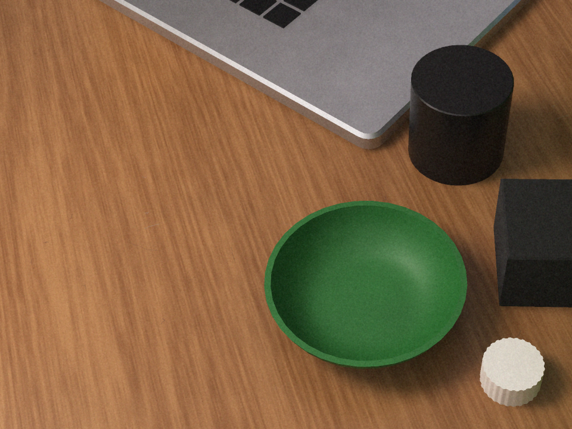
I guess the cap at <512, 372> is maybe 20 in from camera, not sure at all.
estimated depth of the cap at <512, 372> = 18 in
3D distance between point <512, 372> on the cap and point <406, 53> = 8 in
